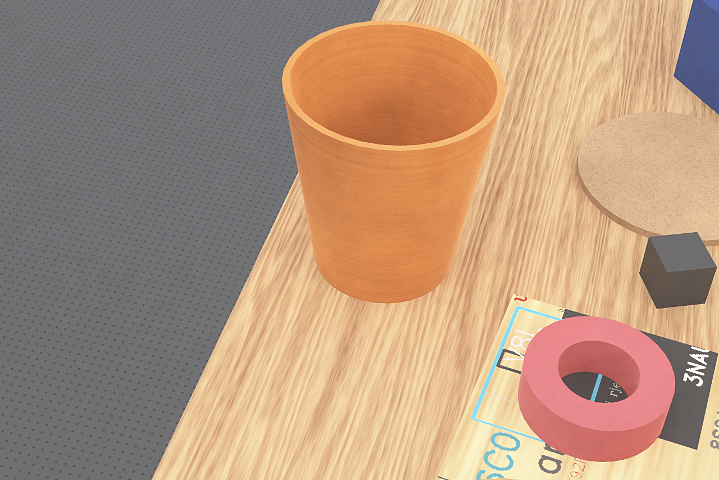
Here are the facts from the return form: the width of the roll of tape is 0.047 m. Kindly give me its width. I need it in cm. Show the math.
Physical size ≈ 4.7 cm, as given
There's nothing to calculate: the width is 4.7 cm.
